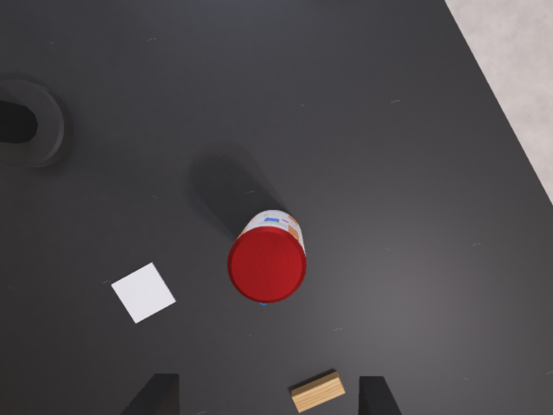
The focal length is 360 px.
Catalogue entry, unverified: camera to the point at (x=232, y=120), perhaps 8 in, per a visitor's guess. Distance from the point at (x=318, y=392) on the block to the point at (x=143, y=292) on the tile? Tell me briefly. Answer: Looks like 9 in.
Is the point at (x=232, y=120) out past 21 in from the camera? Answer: No
